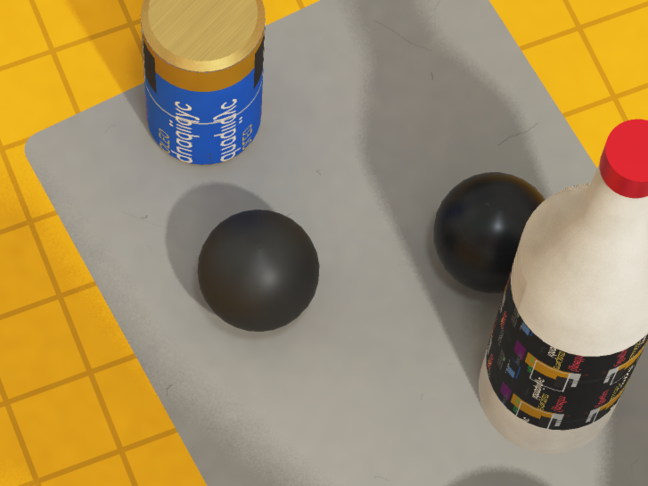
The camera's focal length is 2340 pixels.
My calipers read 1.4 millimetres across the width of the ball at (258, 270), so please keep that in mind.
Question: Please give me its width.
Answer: That 1.4 millimetres doesn't fit this picture. I'd estimate 65 millimetres.

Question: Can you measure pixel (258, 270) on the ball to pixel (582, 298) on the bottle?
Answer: About 215 millimetres apart.

